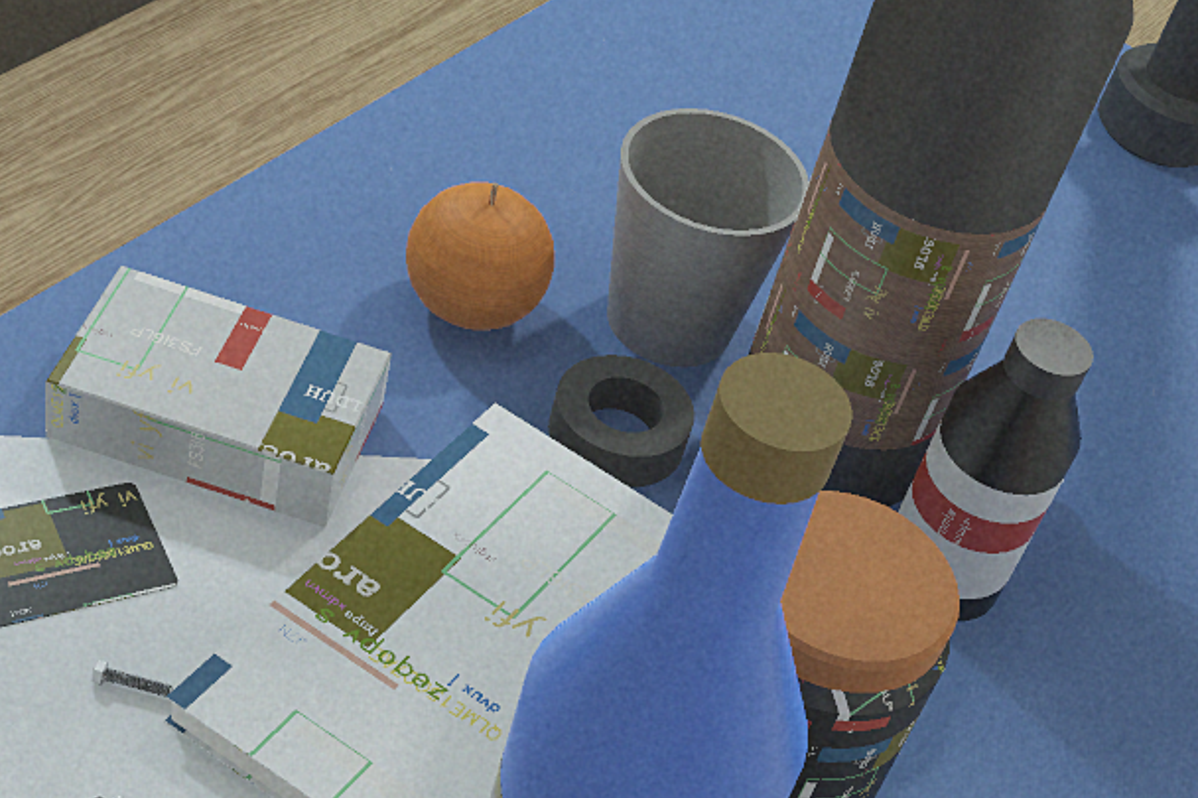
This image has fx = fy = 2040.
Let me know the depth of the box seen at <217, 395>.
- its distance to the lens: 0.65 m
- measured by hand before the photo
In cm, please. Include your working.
Distance = 65.0 cm (from the question)
No estimate is needed, so the answer is 65.0 cm.
